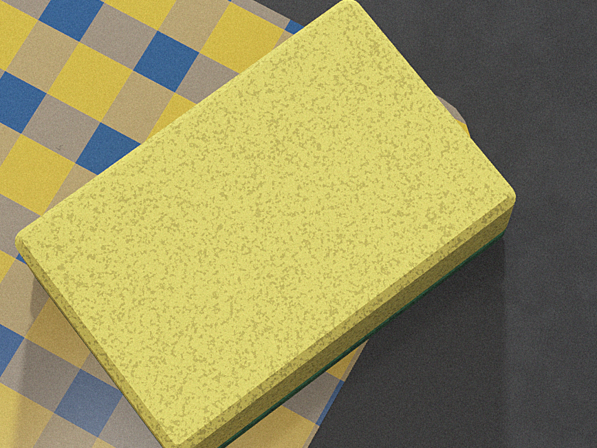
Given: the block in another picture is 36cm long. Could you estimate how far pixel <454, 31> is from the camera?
45.6cm
